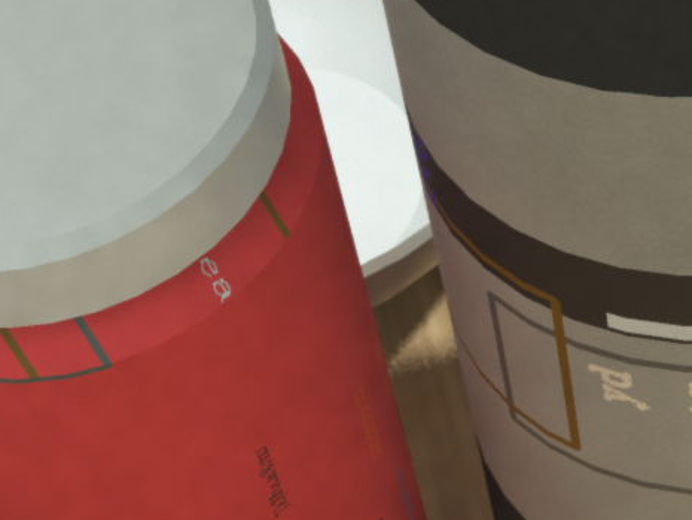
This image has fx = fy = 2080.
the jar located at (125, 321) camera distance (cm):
26.2
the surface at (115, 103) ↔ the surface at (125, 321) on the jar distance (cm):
2.7
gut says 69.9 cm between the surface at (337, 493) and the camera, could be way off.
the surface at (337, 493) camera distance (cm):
31
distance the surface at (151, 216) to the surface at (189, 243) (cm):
0.9
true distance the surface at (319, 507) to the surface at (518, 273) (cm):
5.4
